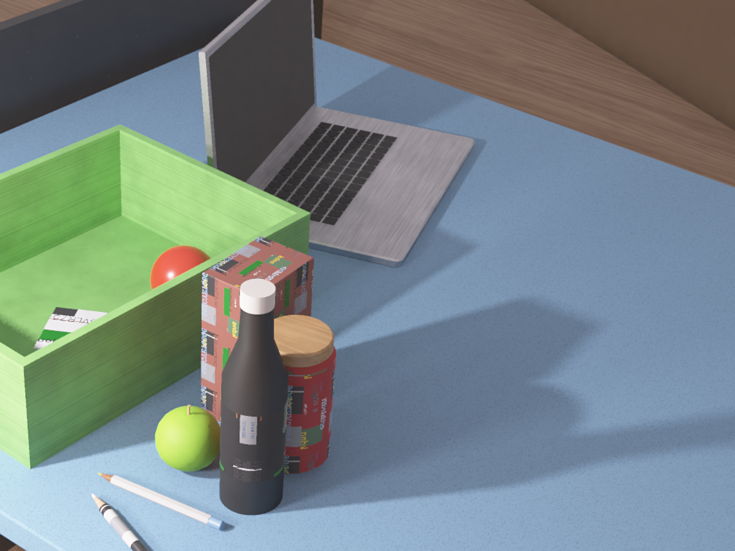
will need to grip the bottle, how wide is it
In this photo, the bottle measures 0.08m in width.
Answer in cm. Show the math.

True size ≈ 8.0 cm (your figure)
So the width is 8.0 cm.
